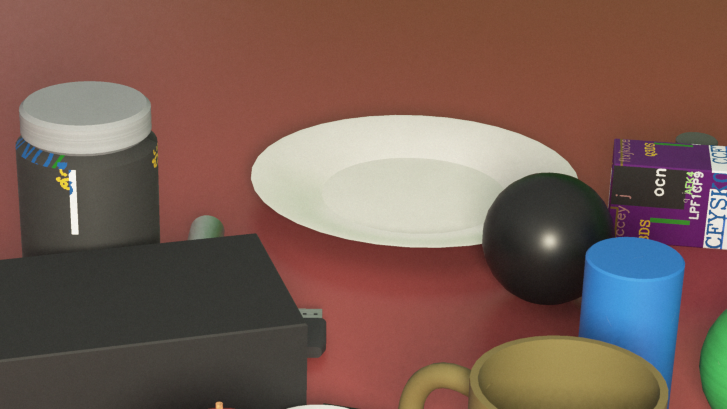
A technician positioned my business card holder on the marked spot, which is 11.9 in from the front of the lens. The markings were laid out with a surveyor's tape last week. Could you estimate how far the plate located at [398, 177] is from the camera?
~39.6 in
